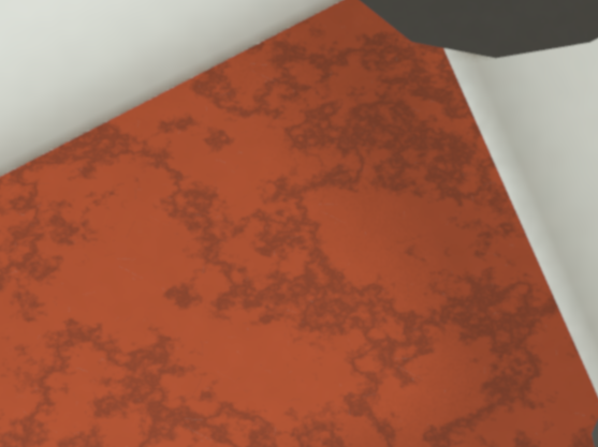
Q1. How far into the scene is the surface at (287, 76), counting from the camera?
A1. 2040 mm.

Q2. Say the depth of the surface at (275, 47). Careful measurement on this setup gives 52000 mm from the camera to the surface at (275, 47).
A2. 52000 mm can't be right. It looks like about 2060 mm.

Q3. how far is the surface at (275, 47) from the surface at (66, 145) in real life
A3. 185 mm.

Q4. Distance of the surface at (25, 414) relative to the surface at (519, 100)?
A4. 1243 mm.

